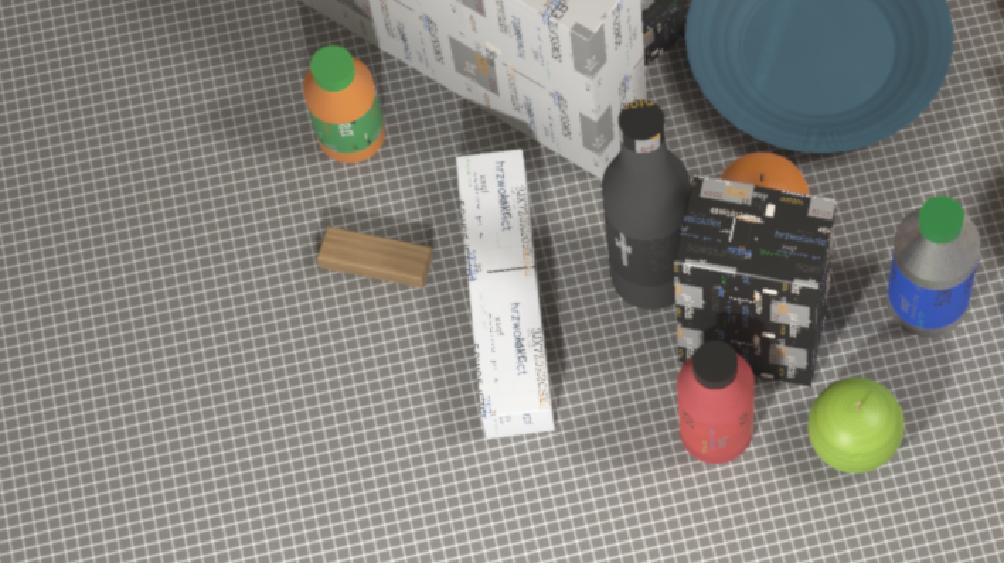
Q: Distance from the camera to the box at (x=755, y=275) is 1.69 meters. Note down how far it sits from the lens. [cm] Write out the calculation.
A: Depth = 169.0 cm (from the question)
No estimate is needed, so the answer is 169.0 cm.
